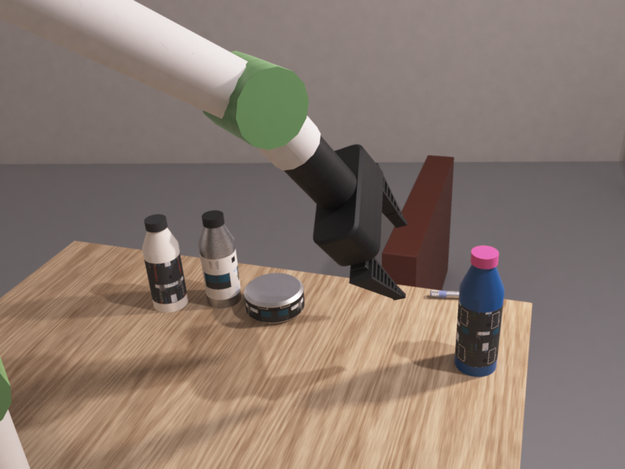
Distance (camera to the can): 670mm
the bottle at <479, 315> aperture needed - 37mm
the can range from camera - 670mm
